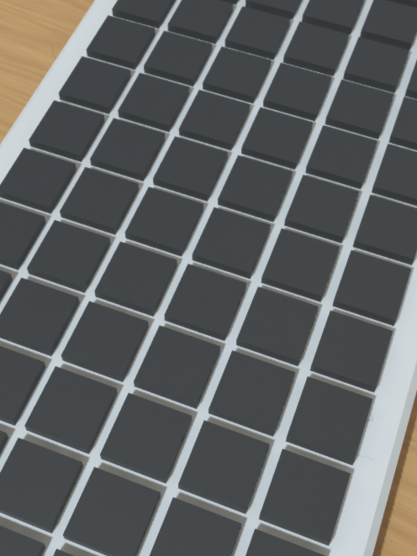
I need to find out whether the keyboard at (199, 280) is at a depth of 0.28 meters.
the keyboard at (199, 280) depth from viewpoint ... 0.23 meters.
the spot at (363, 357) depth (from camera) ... 0.22 meters.
